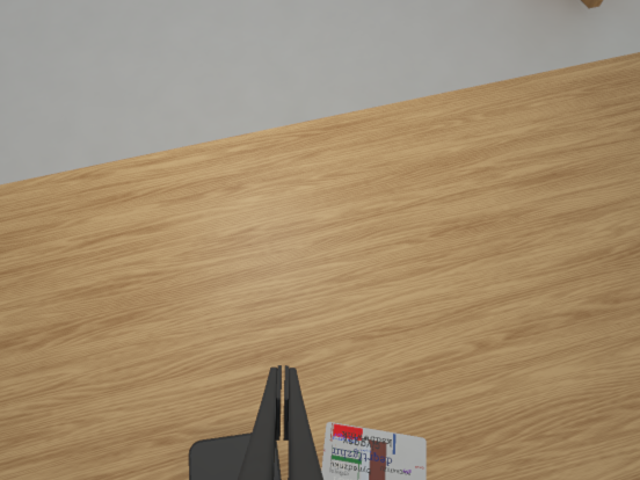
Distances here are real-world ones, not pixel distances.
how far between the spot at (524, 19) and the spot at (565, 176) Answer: 167.3 centimeters
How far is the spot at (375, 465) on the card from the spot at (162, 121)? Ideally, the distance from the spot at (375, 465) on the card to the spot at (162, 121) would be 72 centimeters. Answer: 145 centimeters
